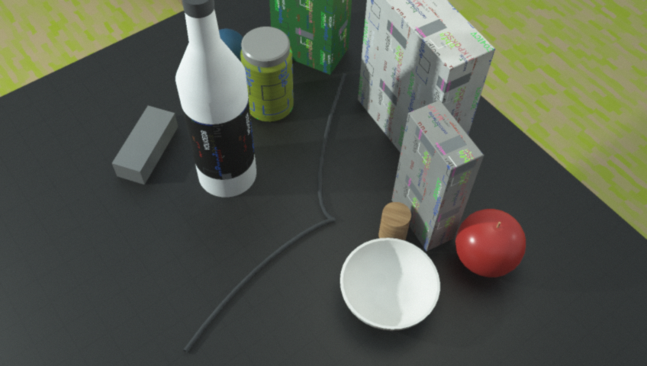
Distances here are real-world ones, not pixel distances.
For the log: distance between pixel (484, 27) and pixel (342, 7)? about 146.5 centimeters
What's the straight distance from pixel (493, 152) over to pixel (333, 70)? about 26 centimeters
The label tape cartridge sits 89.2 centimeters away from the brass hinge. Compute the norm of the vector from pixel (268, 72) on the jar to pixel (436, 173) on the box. about 26.5 centimeters
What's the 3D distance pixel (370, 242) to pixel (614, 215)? about 32.5 centimeters
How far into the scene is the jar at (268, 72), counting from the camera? about 86.8 centimeters
